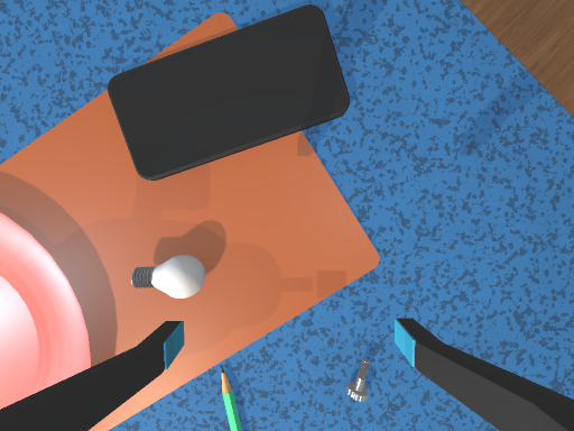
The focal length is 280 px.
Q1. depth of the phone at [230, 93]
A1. 180 millimeters.

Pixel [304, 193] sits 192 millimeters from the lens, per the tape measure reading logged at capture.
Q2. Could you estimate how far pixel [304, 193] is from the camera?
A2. 192 millimeters.

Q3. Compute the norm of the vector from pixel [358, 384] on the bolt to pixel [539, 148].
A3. 202 millimeters.

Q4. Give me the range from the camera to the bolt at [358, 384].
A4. 193 millimeters.

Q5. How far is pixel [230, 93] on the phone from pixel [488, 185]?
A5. 184 millimeters.

